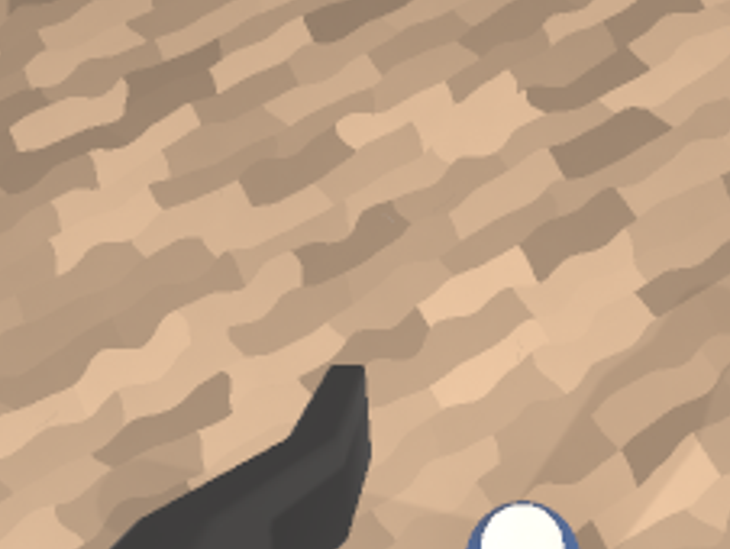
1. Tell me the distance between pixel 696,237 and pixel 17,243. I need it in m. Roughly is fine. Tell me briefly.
The direct distance between pixel 696,237 and pixel 17,243 works out to 0.37 meters.
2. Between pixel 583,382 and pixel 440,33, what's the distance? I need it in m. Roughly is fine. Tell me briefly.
Going straight from pixel 583,382 to pixel 440,33 covers 0.23 meters.
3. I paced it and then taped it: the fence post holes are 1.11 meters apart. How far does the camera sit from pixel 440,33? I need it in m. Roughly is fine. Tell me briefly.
In camera coordinates, pixel 440,33 has a depth of 0.63 meters.
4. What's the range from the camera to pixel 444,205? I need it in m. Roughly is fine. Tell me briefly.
Relative to the camera, pixel 444,205 sits at a depth of 0.58 meters.
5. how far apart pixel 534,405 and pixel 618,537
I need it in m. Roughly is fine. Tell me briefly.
The 3D distance between pixel 534,405 and pixel 618,537 comes to 0.08 meters.
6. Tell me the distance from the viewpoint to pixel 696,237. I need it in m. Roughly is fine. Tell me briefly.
Pixel 696,237 is at a depth of 0.56 meters.
